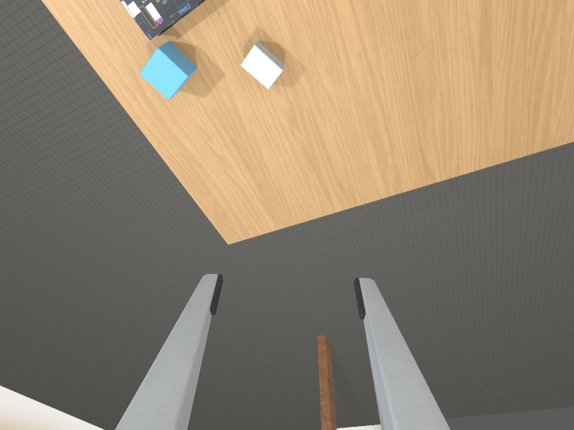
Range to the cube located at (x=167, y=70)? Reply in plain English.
Maybe 35.2cm.
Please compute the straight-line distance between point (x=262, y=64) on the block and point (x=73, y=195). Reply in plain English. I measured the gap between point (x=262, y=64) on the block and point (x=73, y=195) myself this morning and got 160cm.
I get 160cm.
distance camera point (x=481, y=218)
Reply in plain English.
The depth is 151.9cm.
